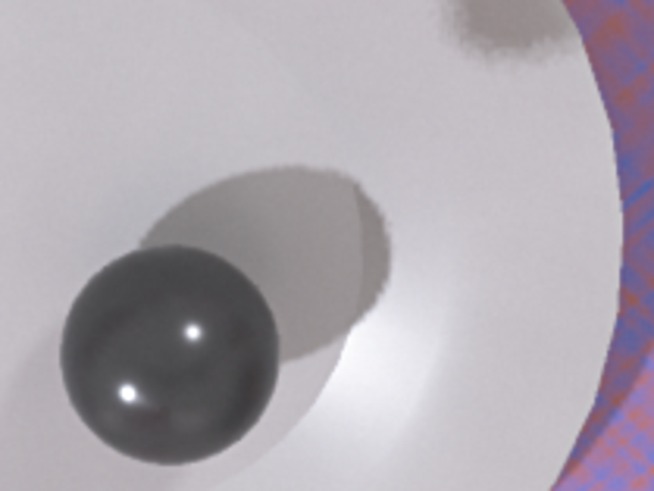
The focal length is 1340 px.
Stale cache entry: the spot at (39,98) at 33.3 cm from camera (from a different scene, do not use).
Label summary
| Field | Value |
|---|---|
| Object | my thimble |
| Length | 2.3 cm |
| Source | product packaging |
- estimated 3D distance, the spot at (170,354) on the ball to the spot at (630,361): 10.2 cm
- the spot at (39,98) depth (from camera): 24 cm
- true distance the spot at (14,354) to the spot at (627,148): 12.3 cm
